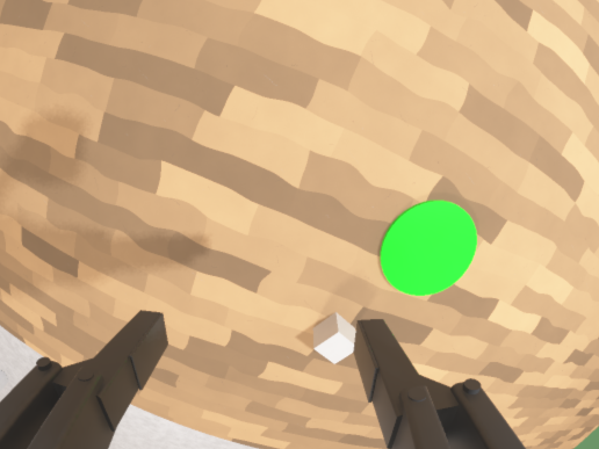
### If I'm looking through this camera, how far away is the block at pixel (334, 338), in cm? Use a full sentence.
The distance between the lens and the block at pixel (334, 338) is 26 cm.

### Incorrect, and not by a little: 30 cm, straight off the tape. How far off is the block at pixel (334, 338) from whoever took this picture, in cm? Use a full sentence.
The distance between the lens and the block at pixel (334, 338) is 30 cm.

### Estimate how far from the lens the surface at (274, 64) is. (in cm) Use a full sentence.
Measured from the camera, the surface at (274, 64) is 24 cm away.

